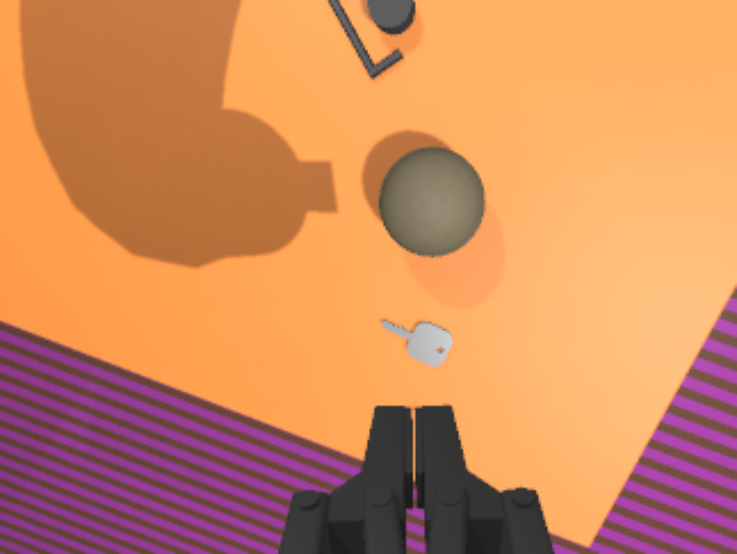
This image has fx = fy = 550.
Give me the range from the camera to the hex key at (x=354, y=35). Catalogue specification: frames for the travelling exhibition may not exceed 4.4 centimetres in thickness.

Roughly 31.9 centimetres.

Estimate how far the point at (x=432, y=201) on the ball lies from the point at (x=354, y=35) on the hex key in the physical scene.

Roughly 11 centimetres.

